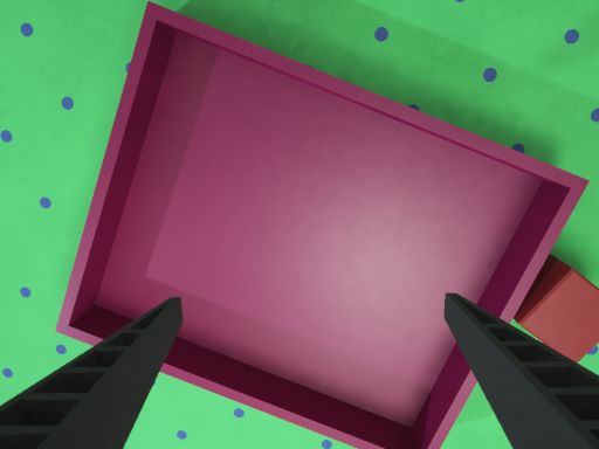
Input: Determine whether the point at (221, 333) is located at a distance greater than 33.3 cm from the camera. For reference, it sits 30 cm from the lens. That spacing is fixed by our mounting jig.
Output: no
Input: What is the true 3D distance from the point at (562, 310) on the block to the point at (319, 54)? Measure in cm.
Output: 19.3 cm
